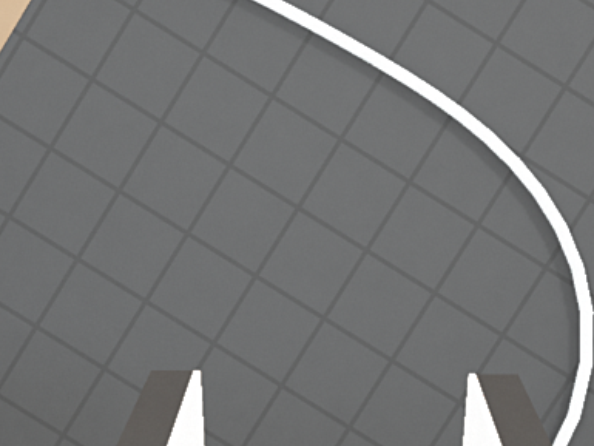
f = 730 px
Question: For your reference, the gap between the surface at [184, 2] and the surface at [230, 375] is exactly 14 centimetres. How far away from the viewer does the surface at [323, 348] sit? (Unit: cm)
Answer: 27.4

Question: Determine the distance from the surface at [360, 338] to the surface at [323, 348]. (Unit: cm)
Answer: 1.4

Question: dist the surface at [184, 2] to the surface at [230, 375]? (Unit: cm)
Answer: 14

